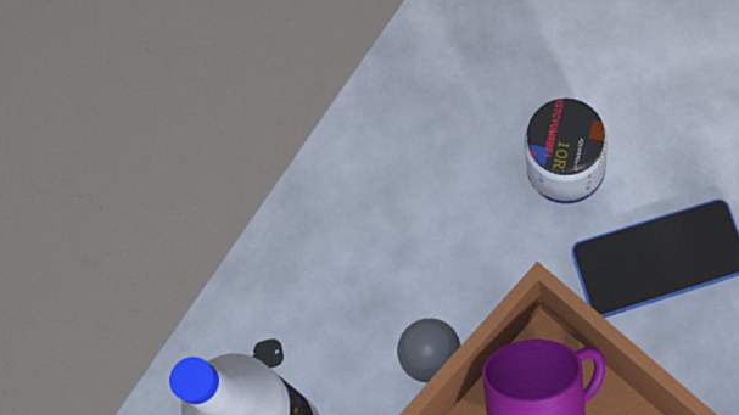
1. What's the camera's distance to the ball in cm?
117.7 centimeters
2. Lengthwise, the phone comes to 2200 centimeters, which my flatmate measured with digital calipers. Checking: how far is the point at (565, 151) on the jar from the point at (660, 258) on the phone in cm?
14.4 centimeters
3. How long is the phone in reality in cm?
It looks closer to 15.2 centimeters, so I'd double-check that 2200 centimeters.
